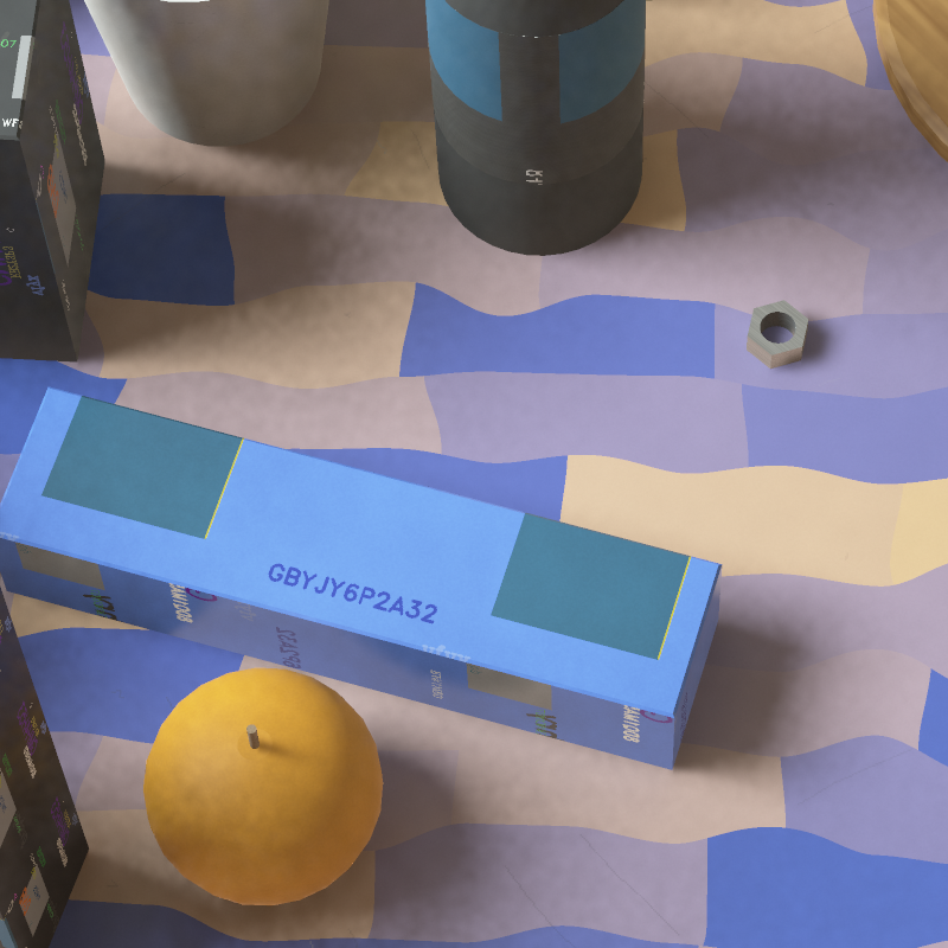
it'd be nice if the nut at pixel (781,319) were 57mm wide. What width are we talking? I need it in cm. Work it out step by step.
Depth ≈ 107.0 cm
Edges: (749, 328), (804, 340)
Size in the image = √((804 - 749)² + (340 - 328)²) = 56 px
Focal length ≈ 3750 px
True size = depth · size in the image / focal length = 107.0 · 56 / 3750 = 1.6 cm
